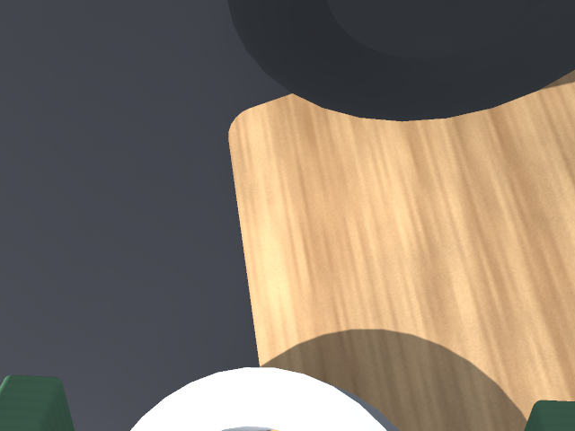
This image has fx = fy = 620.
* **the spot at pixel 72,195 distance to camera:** 27.9cm
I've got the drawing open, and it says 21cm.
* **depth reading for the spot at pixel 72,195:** 21cm
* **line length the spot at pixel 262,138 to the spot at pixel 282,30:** 3.3cm
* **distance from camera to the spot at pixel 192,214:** 19.1cm
